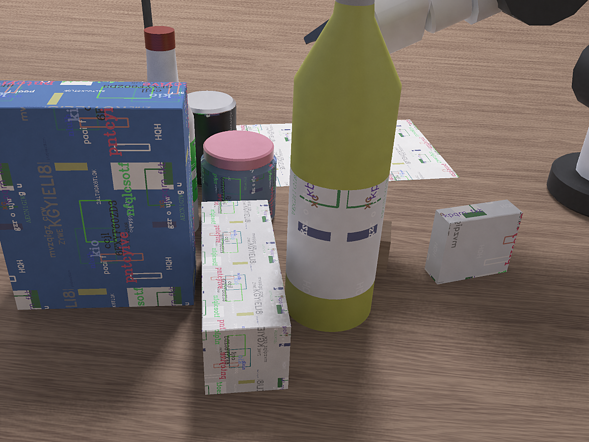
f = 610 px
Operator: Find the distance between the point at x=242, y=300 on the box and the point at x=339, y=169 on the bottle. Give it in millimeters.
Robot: The distance is about 134 mm.
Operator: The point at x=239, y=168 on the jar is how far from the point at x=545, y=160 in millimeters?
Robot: Looks like 509 mm.
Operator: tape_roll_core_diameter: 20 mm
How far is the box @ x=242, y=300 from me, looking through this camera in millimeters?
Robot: Around 508 mm.
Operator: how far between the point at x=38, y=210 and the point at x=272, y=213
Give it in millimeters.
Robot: About 281 mm.
